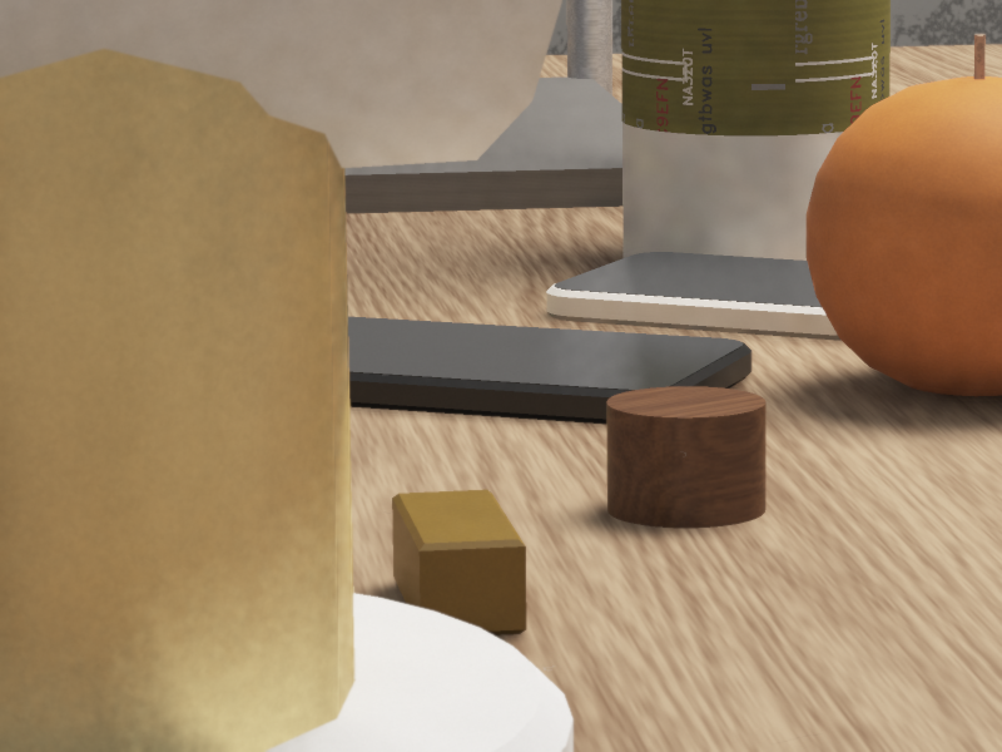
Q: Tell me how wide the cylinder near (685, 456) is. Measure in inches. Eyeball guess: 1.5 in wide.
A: 1.2 in
